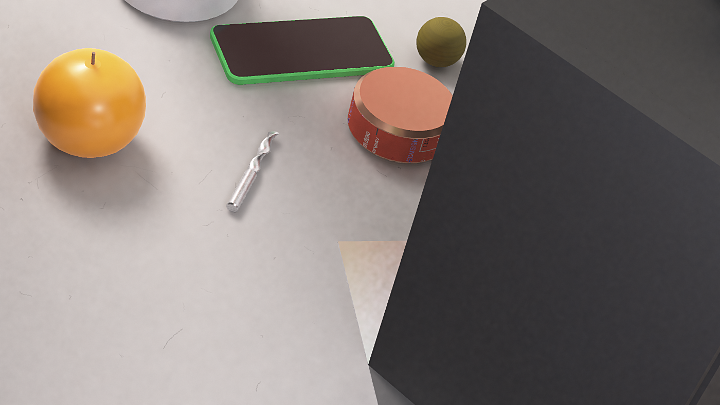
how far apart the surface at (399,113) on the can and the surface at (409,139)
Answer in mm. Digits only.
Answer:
24
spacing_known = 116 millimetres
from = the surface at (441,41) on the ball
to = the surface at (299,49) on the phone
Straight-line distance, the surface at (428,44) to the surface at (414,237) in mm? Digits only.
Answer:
343
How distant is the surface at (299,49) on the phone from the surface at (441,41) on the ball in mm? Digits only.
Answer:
116
